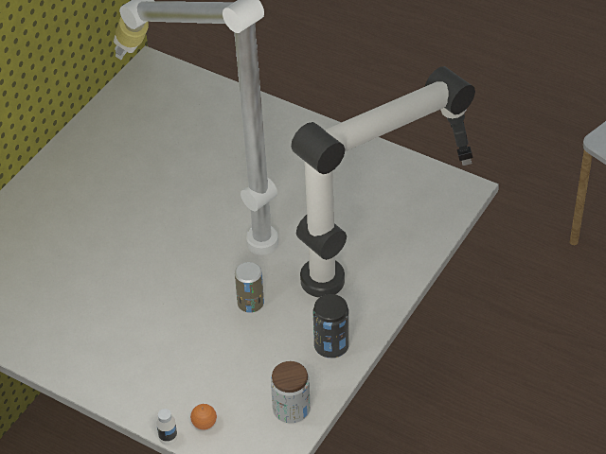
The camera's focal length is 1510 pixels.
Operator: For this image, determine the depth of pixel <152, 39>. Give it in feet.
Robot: 18.7 ft
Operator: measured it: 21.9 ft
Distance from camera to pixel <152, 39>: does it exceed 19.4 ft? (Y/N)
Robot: Y
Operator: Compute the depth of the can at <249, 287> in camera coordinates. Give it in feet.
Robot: 13.9 ft
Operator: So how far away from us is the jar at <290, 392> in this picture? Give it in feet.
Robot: 13 ft
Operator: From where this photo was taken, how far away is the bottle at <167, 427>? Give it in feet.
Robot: 13 ft
